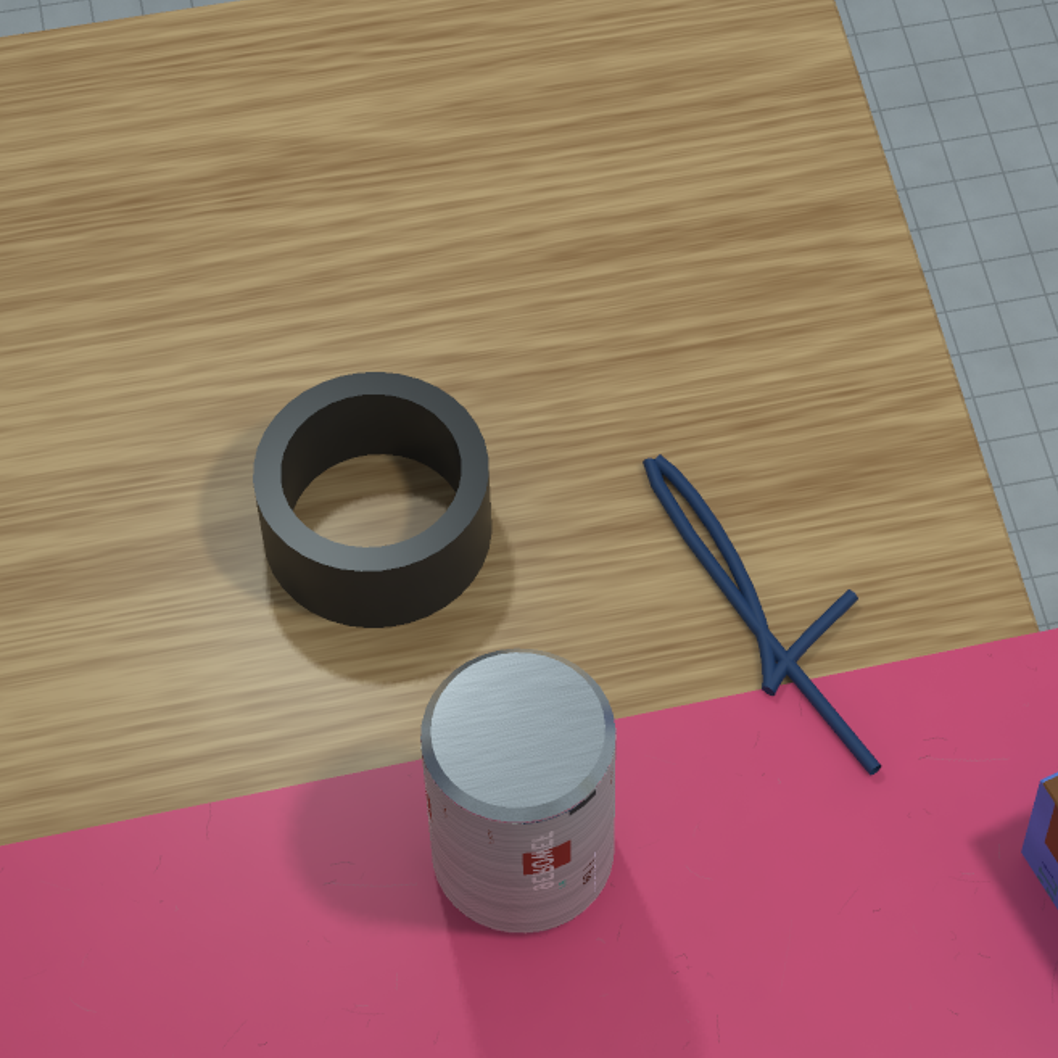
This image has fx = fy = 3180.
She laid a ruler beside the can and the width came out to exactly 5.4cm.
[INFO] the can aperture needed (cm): 5.4
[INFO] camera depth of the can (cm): 90.2
